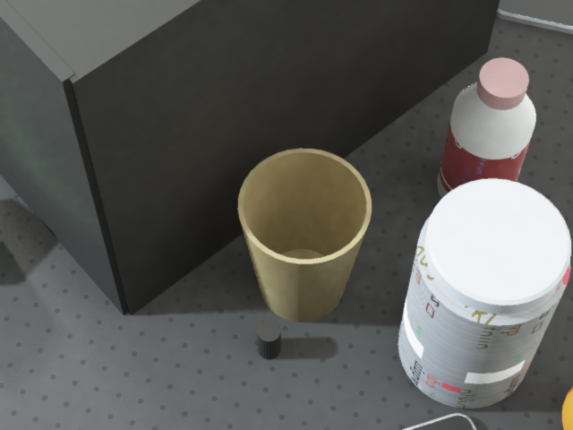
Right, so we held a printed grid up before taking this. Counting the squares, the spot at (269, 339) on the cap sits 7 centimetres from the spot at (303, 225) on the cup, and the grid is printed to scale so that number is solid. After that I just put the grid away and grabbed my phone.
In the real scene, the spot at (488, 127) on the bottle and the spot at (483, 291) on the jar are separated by 12 centimetres, point to point.
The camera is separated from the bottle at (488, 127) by 62 centimetres.
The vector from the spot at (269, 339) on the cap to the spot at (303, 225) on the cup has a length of 7 centimetres.
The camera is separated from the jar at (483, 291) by 53 centimetres.
